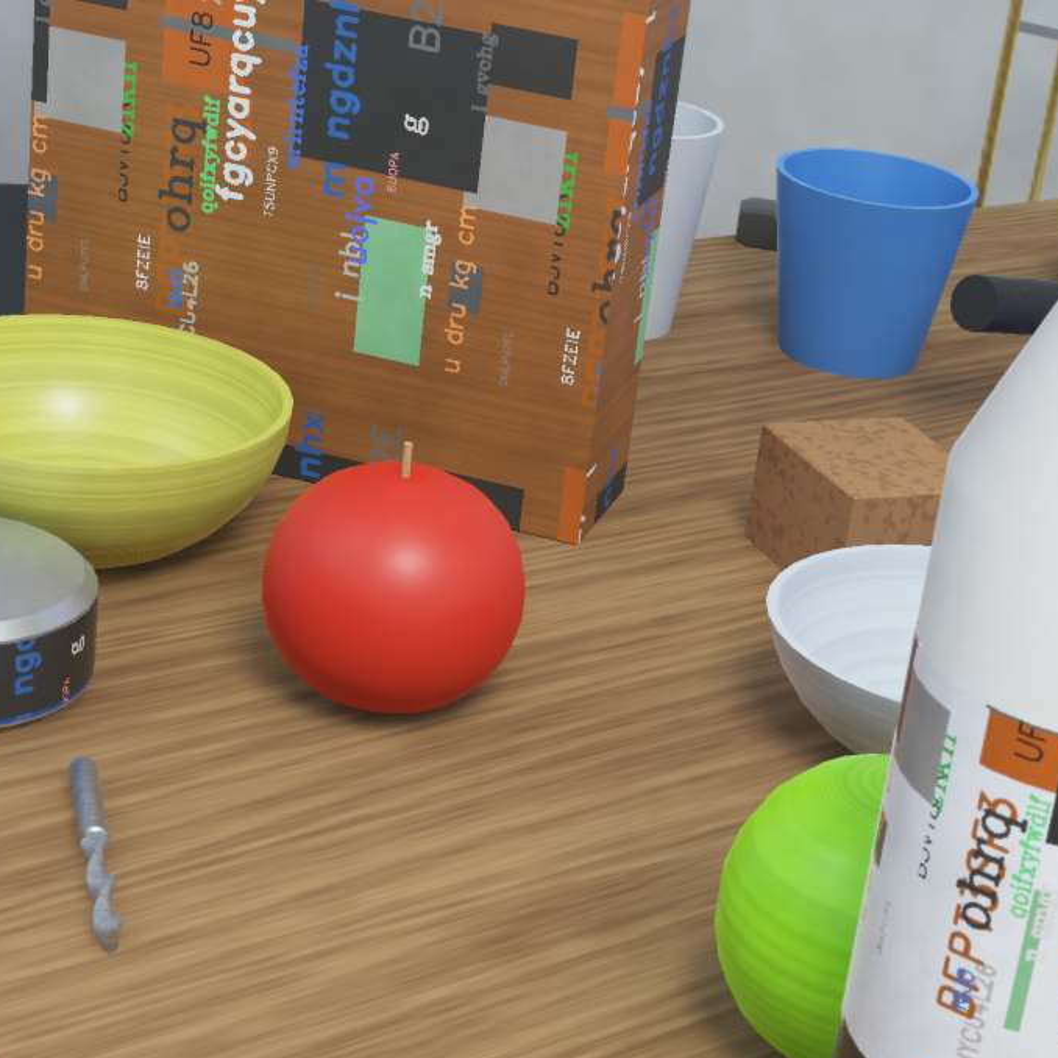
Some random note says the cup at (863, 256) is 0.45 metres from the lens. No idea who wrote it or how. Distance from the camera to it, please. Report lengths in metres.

About 1.081 metres.

